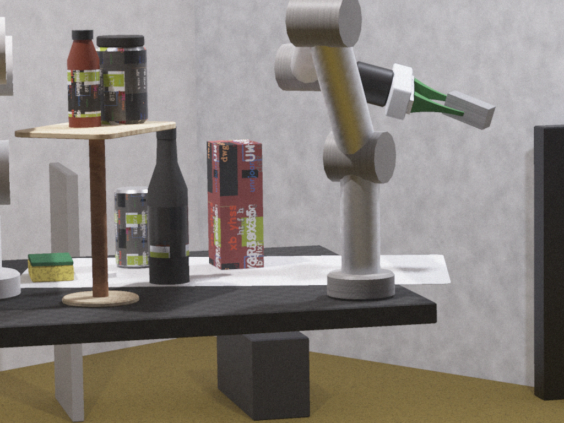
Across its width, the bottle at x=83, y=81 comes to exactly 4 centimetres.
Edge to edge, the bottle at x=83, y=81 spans 4 centimetres.
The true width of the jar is 6 centimetres.
